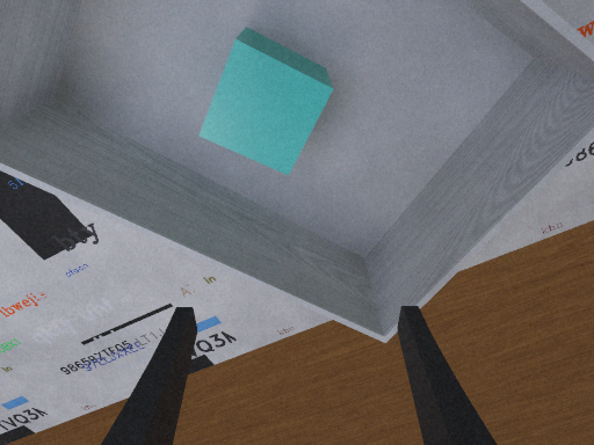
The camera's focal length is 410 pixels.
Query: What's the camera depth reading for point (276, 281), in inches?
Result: approx. 9.7 inches
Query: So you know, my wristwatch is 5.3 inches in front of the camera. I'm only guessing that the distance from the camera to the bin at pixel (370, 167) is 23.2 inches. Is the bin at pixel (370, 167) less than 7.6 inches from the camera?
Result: no
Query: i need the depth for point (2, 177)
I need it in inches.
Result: approx. 11.7 inches
